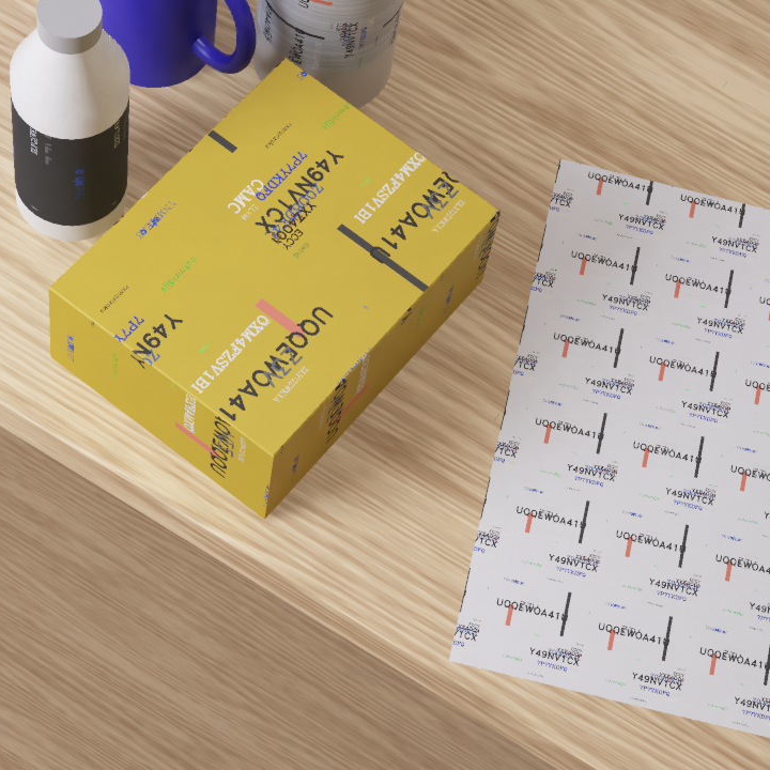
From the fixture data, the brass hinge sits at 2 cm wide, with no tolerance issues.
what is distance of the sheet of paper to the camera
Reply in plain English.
129 cm, roughly.
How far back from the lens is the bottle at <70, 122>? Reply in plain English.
Close to 120 cm.
